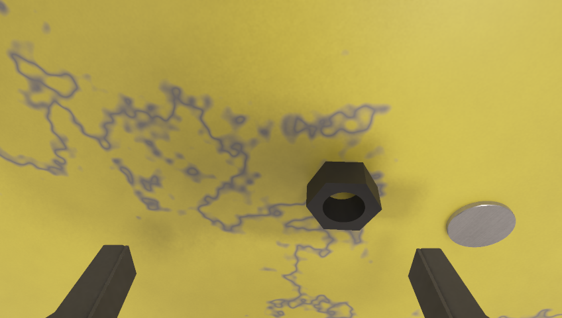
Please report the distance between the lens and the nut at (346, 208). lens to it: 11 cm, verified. 11 cm
